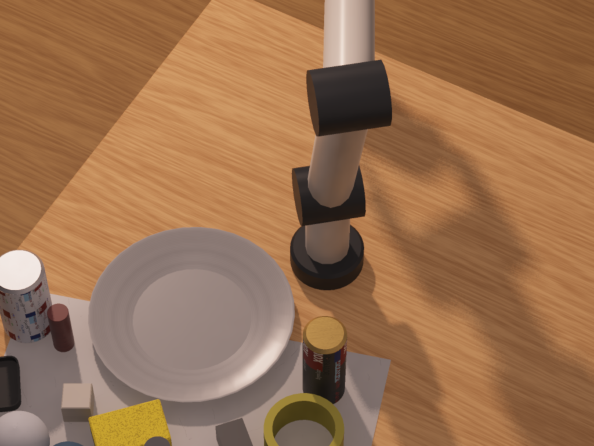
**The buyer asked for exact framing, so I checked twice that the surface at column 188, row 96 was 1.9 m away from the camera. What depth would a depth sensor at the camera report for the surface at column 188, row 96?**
1.9 m.

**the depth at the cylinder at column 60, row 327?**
1.68 m.

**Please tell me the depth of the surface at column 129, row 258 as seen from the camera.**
1.76 m.

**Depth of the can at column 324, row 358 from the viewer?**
1.61 m.

